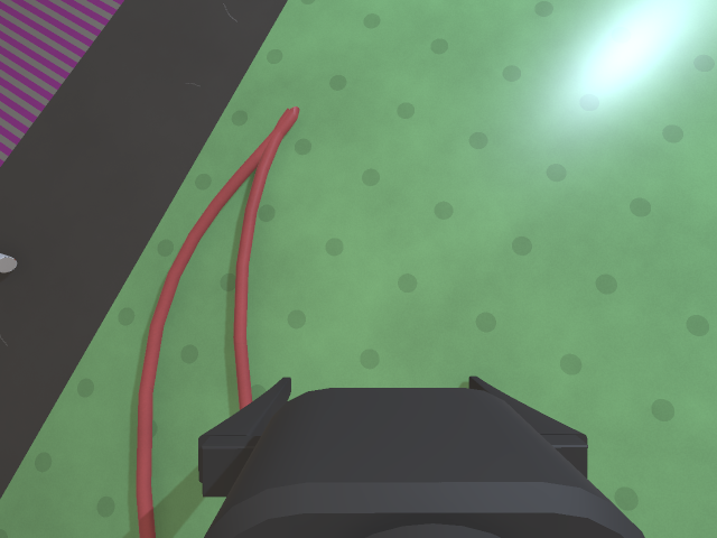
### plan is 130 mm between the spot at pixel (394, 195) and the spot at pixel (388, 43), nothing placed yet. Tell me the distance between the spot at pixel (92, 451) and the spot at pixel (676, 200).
353 mm.

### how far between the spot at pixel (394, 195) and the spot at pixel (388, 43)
100 mm.

